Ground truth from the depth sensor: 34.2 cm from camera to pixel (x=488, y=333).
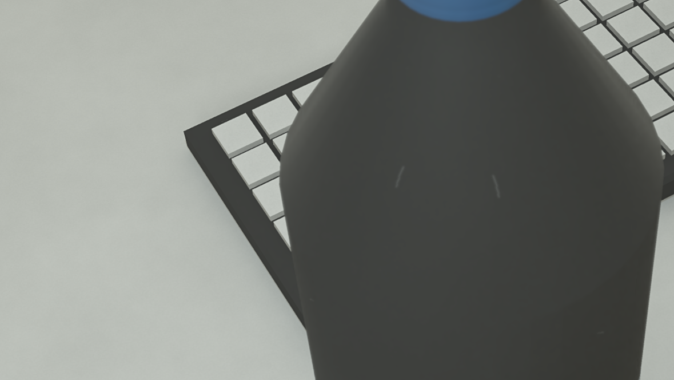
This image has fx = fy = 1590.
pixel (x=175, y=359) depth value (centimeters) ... 61.6
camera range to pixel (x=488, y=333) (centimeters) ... 34.2
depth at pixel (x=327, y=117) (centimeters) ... 34.6
